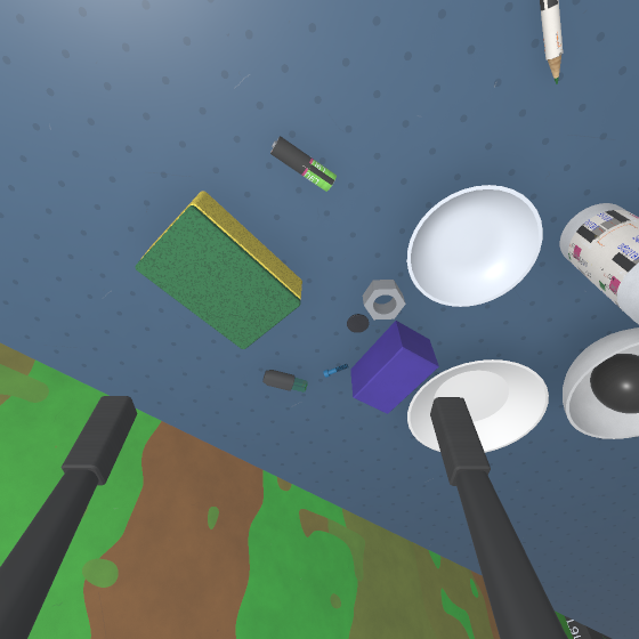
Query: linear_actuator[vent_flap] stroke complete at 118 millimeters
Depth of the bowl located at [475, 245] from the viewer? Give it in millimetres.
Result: 343 millimeters.
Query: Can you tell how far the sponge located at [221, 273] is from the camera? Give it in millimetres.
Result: 319 millimeters.
